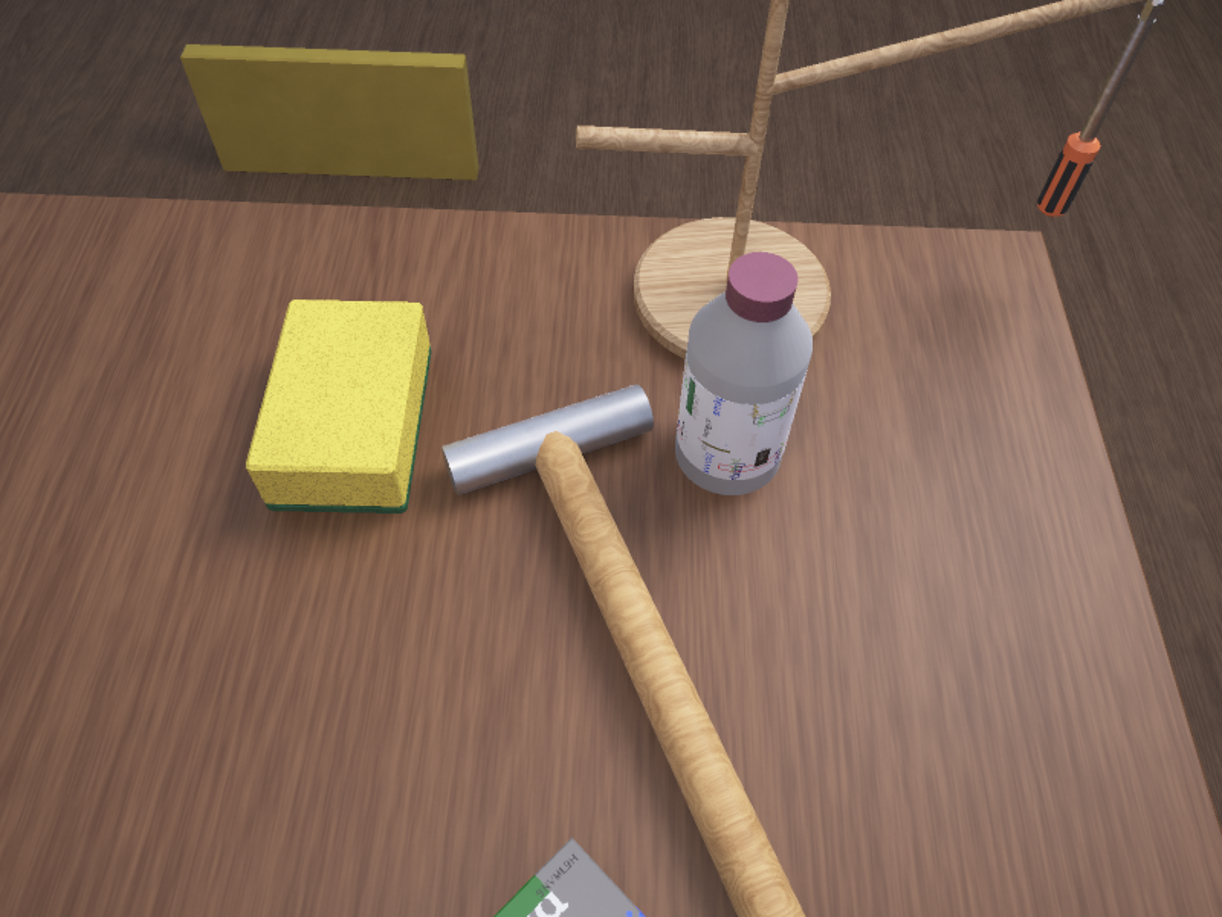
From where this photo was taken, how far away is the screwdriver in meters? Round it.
Its depth is about 0.52 m.
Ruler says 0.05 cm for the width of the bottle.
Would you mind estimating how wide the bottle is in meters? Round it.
I think there's been a mix-up: it looks like 0.05 m, not 0.05 cm.
